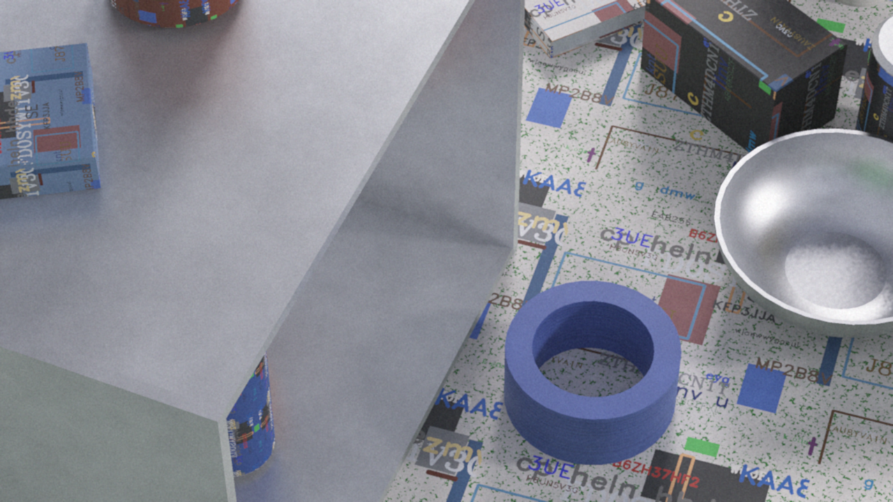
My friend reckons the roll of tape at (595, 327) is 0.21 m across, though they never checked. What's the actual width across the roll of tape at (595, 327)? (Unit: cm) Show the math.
Depth ≈ 144.9 cm
Edges: (505, 362), (677, 382)
Apparent size = √((677 - 505)² + (382 - 362)²) = 173 px
Focal length ≈ 2350 px
True size = depth · apparent size / focal length = 144.9 · 173 / 2350 = 10.7 cm
